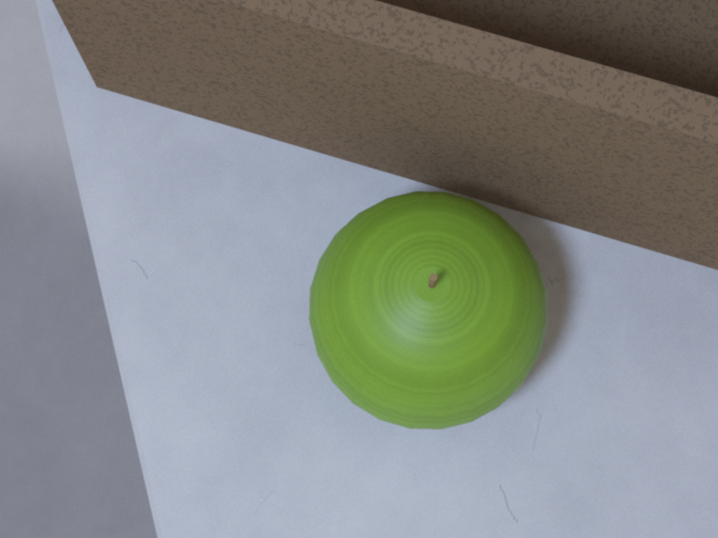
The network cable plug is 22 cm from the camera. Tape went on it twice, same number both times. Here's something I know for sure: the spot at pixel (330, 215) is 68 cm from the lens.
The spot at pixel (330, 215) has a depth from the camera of 68 cm.
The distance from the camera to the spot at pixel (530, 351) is 59 cm.
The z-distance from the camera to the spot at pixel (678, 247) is 66 cm.
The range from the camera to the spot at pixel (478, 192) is 67 cm.
